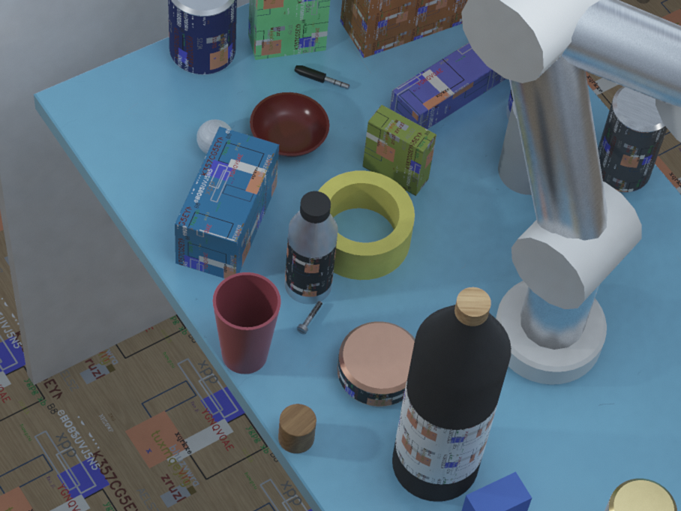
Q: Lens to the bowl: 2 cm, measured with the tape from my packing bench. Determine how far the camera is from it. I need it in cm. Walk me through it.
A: 2 cm can't be right, so I'll go by the picture.
True size ~ 8.2 cm
Opposite edges: (261, 100), (319, 145)
Size in pixels = sqrt((319 - 261)**2 + (145 - 100)**2) = 73 px
Focal length ~ 1840 px
Depth = focal length * true size / size in pixels = 1840 * 8.2 / 73 = 206.7 cm
